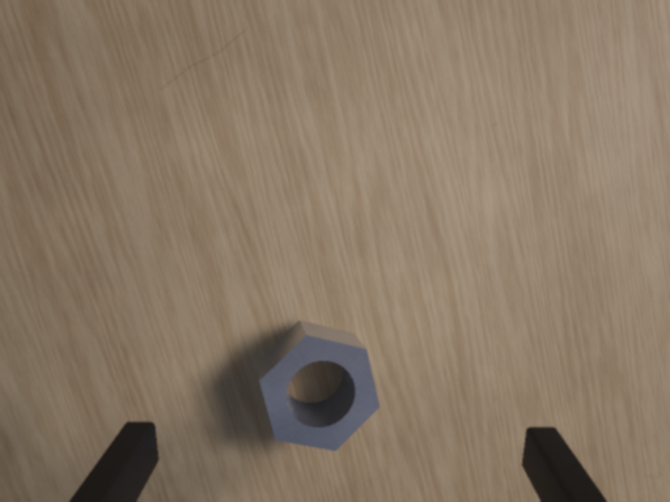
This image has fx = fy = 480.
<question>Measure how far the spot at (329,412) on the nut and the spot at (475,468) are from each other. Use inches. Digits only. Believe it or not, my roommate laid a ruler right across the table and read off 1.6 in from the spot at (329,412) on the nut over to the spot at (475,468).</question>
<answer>1.6</answer>
